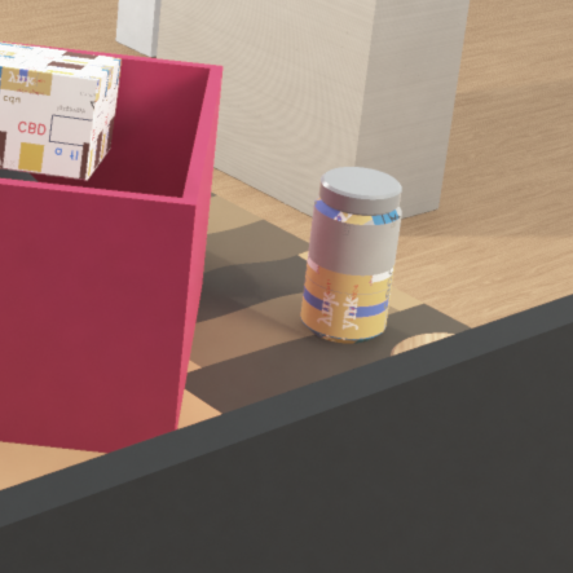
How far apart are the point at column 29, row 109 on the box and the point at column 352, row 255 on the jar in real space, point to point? 26.4 cm
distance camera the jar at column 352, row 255 130.8 cm
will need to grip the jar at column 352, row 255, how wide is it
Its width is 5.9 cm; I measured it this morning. 5.9 cm
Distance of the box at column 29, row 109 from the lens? 116.1 cm
